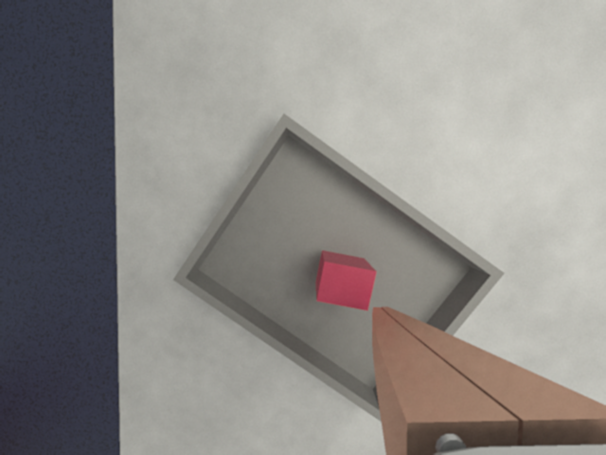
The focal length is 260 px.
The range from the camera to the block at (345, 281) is 164 millimeters.
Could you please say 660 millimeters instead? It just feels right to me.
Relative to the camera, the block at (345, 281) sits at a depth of 164 millimeters.
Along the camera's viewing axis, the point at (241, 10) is 187 millimeters out.
